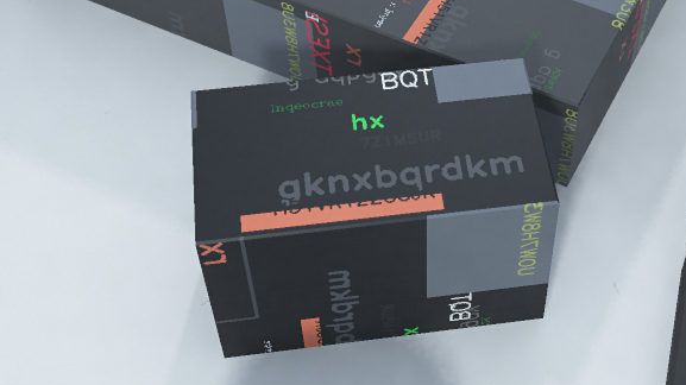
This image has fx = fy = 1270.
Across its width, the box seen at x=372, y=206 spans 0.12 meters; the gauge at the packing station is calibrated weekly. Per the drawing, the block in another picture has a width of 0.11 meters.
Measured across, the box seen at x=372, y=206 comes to 0.12 meters.
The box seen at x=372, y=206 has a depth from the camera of 0.42 meters.
